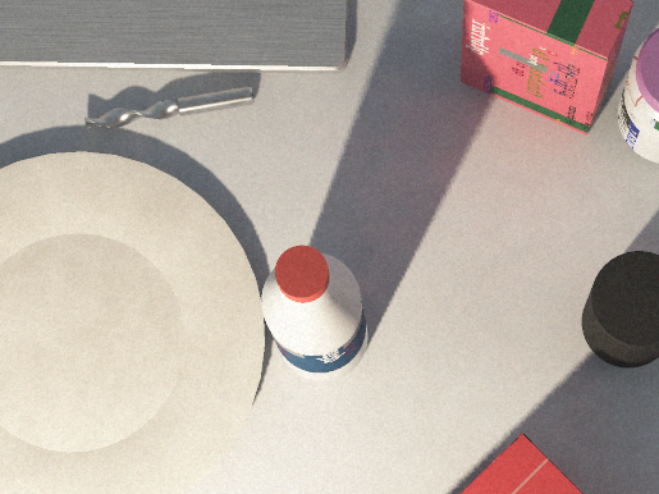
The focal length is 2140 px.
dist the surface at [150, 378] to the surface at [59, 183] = 0.15 m
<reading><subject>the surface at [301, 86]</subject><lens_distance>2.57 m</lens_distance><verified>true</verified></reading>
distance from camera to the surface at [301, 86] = 2.57 m
